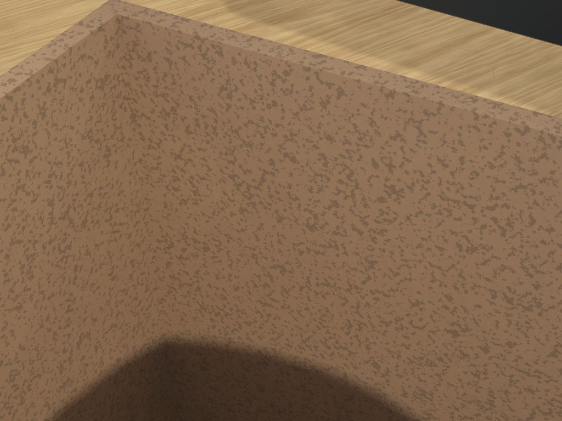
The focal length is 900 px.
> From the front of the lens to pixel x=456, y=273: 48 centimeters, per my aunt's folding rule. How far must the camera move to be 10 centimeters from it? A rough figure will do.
Going by the figure you gave, it's 38 centimeters.
